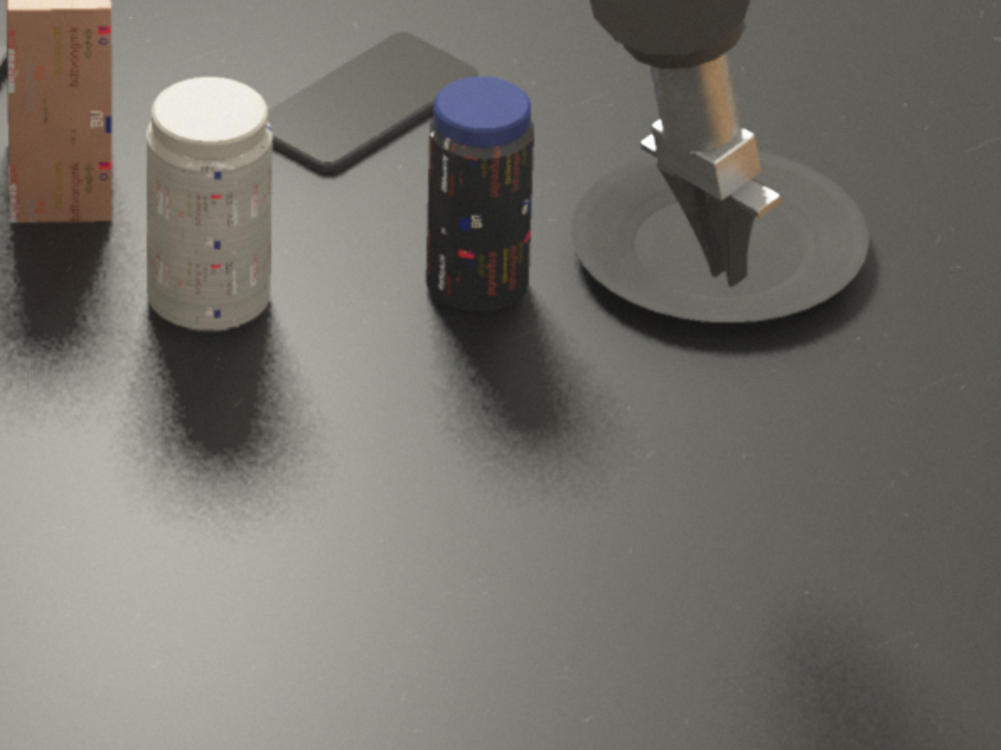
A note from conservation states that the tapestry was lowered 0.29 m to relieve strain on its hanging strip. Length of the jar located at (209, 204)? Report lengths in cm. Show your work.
Distance ≈ 477.1 cm
Edge pixels: (209, 78), (209, 331)
Span in pixels = 331 - 78 = 253 px
Focal length ≈ 7580 px
True span = distance · span in pixels / focal length = 477.1 · 253 / 7580 = 15.9 cm
